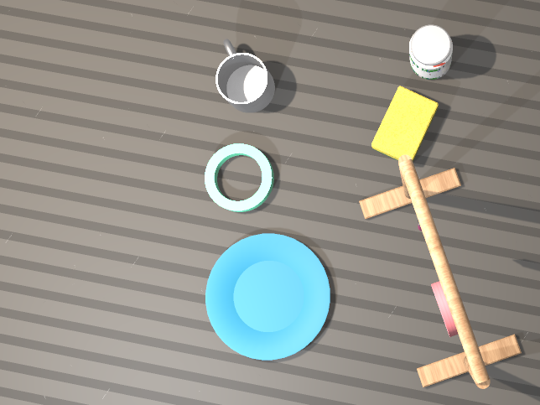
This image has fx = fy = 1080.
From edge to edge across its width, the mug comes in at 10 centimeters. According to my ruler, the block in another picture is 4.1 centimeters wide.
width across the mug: 10 centimeters
